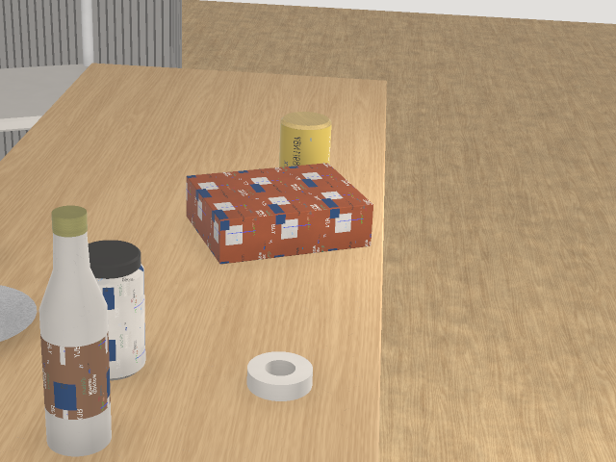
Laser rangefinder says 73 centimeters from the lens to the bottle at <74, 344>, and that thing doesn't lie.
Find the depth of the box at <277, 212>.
The camera is 105 centimeters from the box at <277, 212>.

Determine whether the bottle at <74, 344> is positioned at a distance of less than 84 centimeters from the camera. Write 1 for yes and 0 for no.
1

